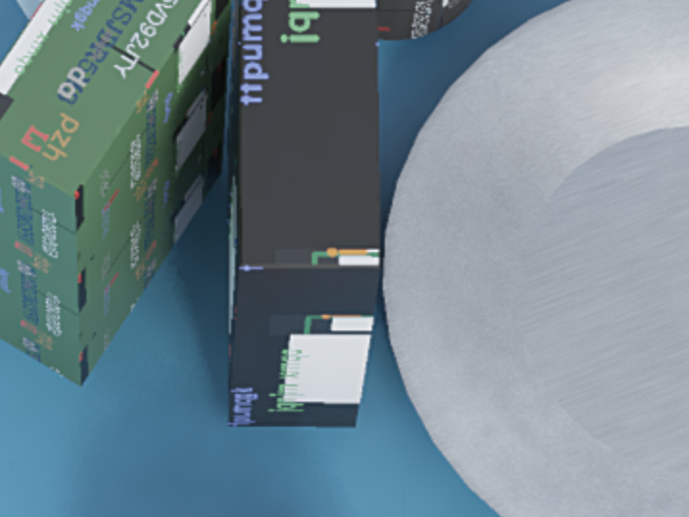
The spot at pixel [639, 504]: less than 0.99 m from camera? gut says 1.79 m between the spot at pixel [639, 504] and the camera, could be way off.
nope
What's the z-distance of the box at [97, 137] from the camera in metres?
The camera is separated from the box at [97, 137] by 1.34 m.
